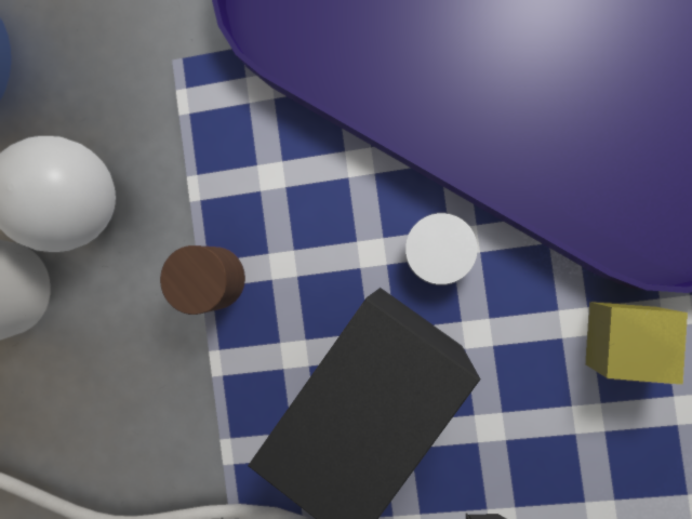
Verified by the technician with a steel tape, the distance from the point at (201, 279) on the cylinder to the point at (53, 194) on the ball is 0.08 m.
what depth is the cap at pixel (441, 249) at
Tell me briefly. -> The depth is 0.27 m.
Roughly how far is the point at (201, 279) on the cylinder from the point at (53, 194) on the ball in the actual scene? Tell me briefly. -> 0.08 m
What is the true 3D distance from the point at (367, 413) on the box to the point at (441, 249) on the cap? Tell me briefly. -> 0.1 m
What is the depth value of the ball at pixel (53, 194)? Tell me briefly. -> 0.26 m from the camera.
